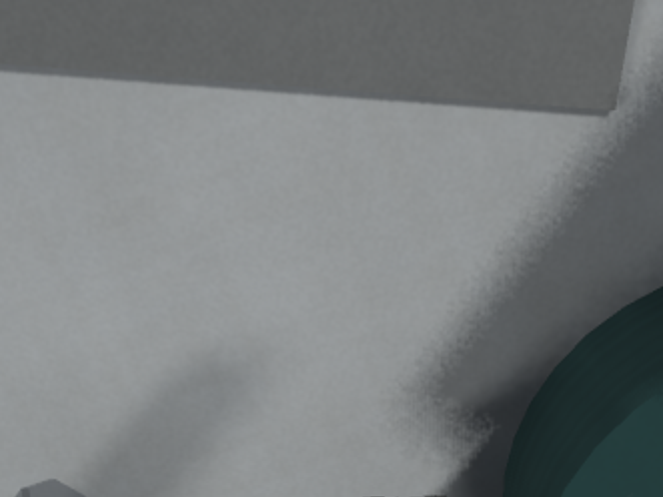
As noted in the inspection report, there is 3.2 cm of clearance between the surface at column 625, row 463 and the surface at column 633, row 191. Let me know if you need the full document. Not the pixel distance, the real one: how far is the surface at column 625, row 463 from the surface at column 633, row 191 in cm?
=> 3.2 cm
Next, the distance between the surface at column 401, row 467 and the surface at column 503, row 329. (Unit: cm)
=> It comes to 2.4 cm.
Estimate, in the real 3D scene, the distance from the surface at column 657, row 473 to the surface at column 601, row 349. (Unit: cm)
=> Straight line: 1.7 cm.
